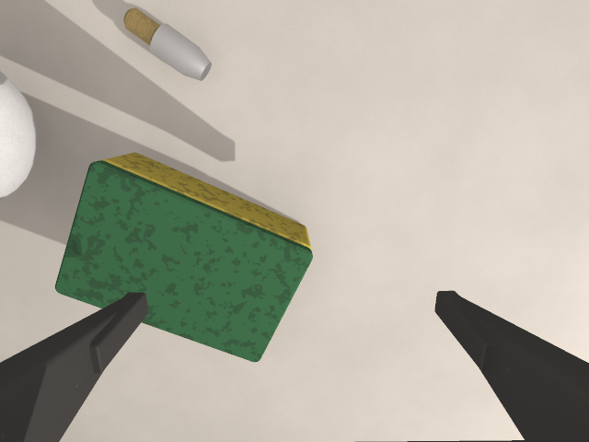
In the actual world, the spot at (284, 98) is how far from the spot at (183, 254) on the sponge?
About 3.3 inches.
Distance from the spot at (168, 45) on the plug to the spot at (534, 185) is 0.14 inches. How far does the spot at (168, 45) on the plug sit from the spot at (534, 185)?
I think there's been a mix-up: it looks like 7.2 inches, not 0.14 inches.
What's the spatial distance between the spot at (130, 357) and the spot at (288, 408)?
About 4 inches.
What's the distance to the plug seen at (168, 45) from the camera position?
About 5.2 inches.
